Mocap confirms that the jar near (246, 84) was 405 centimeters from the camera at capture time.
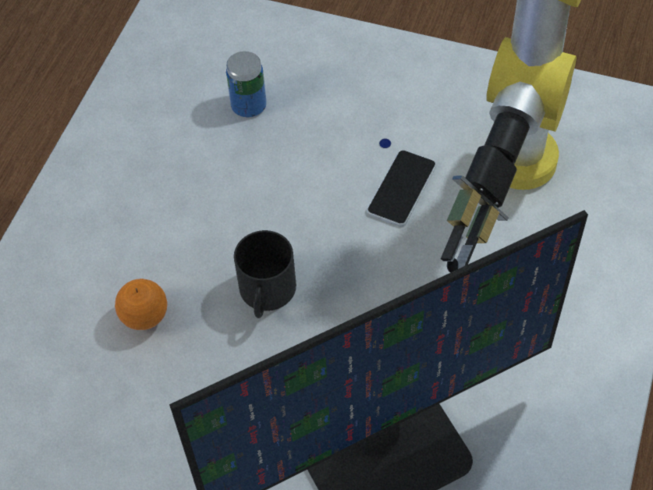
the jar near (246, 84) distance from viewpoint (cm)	405
